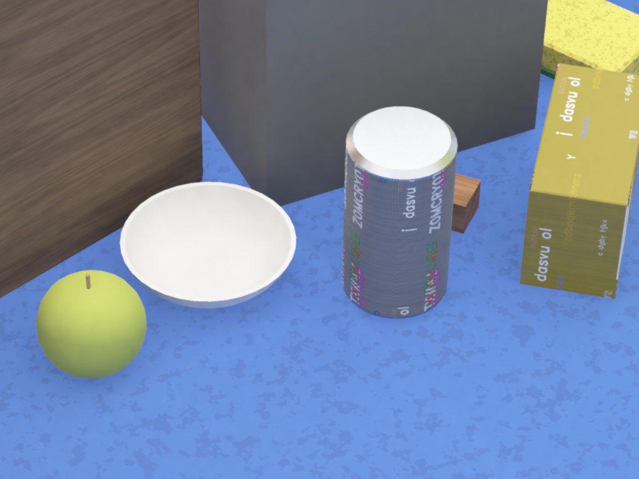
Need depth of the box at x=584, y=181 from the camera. 1.39 m
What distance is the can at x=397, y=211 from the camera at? 1.34 m
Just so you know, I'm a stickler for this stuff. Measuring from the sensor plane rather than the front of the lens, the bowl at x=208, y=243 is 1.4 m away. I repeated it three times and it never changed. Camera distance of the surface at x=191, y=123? 1.41 m
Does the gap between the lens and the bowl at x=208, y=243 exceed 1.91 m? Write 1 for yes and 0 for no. 0
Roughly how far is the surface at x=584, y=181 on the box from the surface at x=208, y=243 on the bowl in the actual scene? 0.24 m
